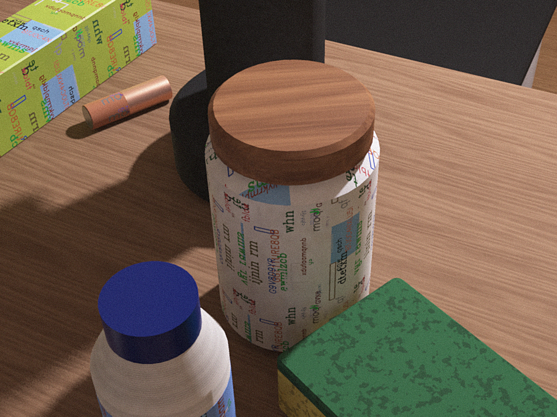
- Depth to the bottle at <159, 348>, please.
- Depth: 24.2 centimetres.
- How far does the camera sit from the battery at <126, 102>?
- About 46 centimetres.
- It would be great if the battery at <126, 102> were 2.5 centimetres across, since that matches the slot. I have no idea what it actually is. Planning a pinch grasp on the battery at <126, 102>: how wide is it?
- Somewhere near 1.4 centimetres.
